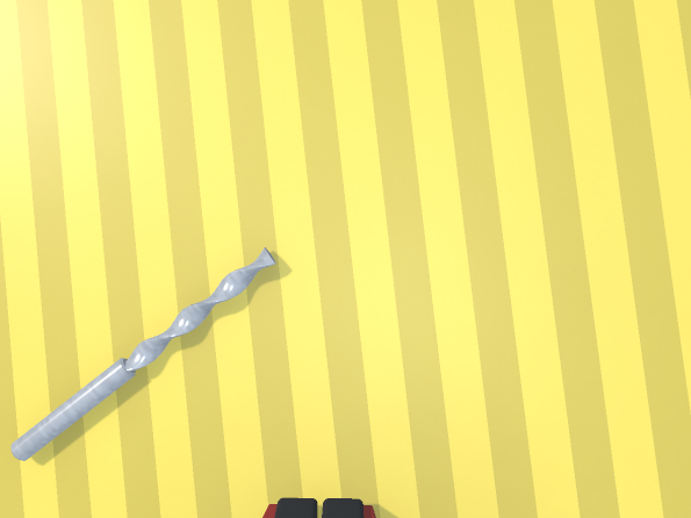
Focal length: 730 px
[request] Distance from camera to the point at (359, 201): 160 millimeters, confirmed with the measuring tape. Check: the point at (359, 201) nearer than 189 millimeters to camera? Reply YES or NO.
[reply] YES
